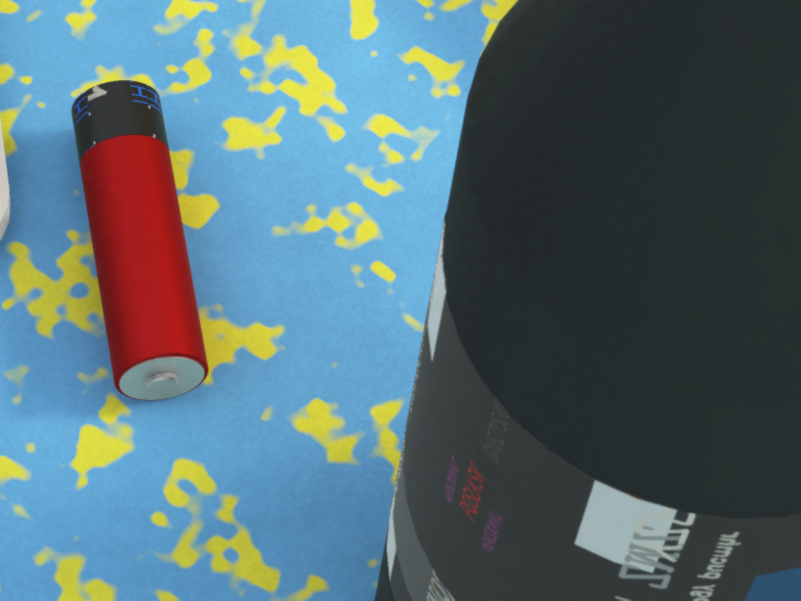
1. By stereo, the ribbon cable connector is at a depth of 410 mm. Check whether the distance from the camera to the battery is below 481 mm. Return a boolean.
true
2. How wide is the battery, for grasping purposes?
14 mm
